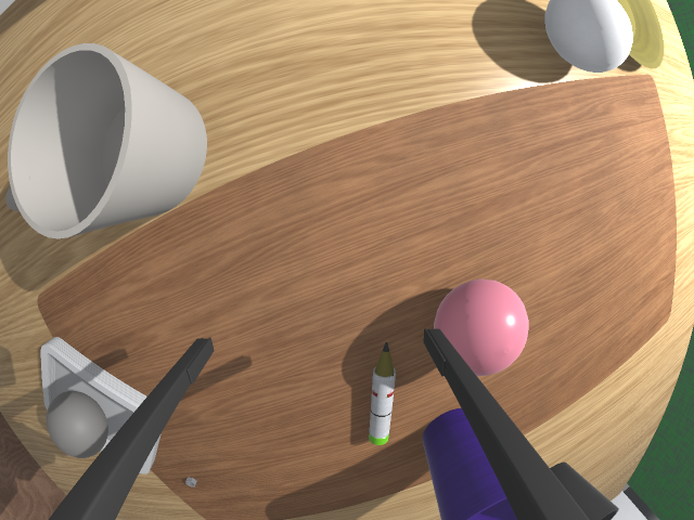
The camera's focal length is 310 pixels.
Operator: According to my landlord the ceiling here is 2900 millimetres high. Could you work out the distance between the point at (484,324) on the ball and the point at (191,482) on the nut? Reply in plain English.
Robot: 283 millimetres
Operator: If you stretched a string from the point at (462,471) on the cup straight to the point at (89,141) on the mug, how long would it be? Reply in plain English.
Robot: I get 303 millimetres.
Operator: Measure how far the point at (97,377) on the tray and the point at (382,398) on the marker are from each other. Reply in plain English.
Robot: Around 214 millimetres, point to point.
